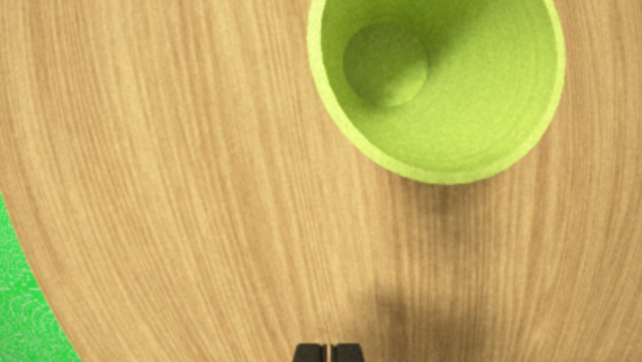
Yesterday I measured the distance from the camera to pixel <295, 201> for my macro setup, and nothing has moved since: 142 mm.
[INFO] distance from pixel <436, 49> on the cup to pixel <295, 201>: 83 mm
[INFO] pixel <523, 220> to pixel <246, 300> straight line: 143 mm
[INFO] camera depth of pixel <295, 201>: 142 mm
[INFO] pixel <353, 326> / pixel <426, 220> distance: 67 mm
